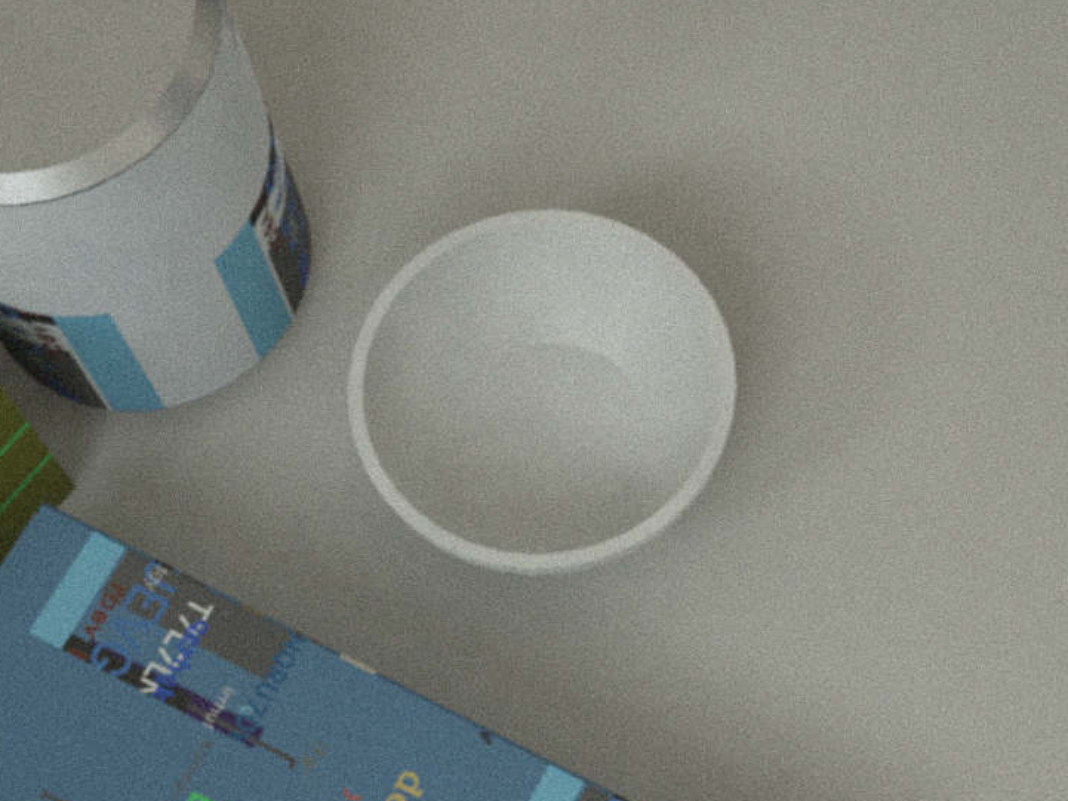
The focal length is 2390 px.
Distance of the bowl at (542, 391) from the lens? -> 0.528 m.
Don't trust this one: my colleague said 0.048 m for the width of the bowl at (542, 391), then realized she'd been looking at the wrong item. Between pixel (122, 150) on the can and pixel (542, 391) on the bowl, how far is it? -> 0.125 m.
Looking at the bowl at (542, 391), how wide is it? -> 0.081 m.
